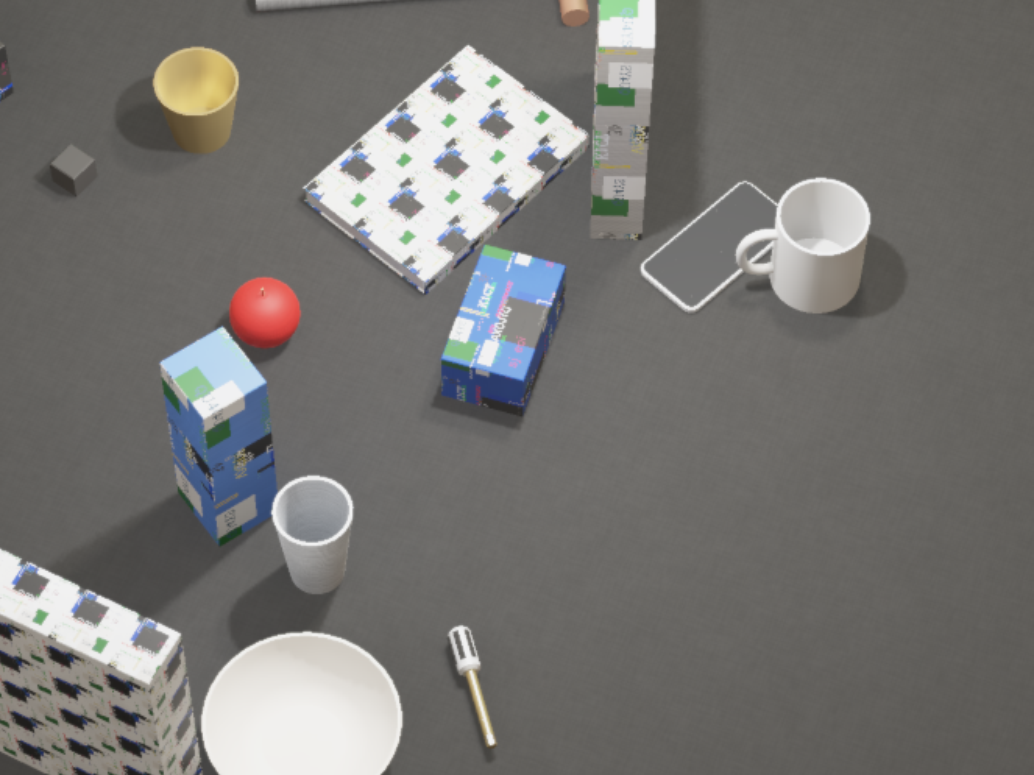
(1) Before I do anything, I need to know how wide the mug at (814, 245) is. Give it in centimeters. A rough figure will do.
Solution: It's about 12 cm across.
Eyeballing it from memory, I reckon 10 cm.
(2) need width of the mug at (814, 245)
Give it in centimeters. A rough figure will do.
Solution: 12 cm or so.
